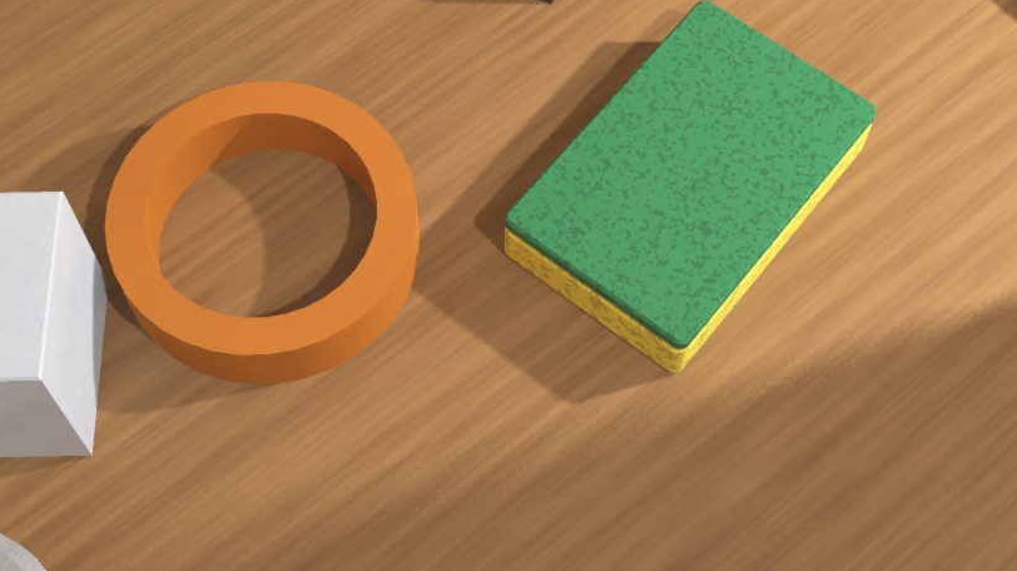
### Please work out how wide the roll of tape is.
Maybe 10 cm.

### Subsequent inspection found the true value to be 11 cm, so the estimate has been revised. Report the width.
The stated value is 11 cm.

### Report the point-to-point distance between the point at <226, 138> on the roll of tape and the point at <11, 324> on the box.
Straight line: 13 cm.

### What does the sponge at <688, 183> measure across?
8 cm wide.

